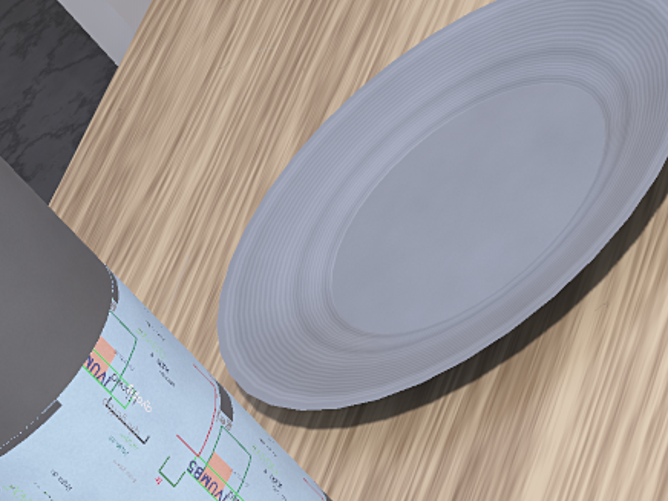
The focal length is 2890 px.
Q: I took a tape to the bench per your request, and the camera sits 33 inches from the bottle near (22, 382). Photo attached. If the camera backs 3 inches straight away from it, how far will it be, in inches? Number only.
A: 36
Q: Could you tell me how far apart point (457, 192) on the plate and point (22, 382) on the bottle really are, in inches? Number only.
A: 11.5
